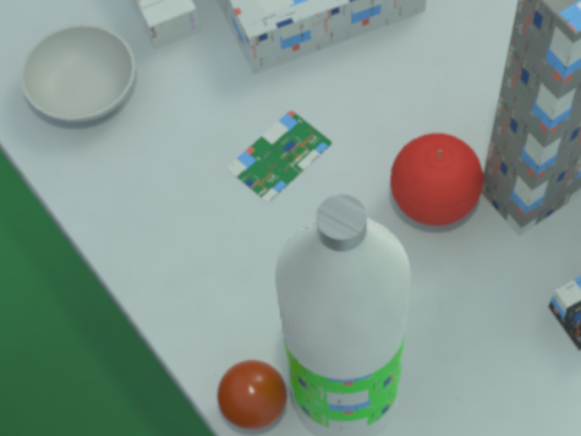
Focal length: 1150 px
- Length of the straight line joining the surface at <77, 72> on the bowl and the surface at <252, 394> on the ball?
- About 39 cm.
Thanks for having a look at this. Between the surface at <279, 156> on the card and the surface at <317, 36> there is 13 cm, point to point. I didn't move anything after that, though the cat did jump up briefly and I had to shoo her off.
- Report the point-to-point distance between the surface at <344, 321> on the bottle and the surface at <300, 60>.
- About 46.9 cm.
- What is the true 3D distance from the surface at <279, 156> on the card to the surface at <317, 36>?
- 13 cm.
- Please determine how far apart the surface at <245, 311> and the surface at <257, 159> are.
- About 15.8 cm.
